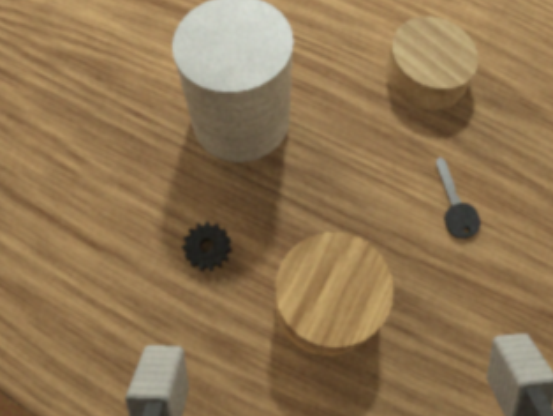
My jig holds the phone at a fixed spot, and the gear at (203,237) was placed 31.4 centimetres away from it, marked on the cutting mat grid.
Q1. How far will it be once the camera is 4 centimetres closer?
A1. 27.4 centimetres

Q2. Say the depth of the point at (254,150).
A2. 32.6 centimetres

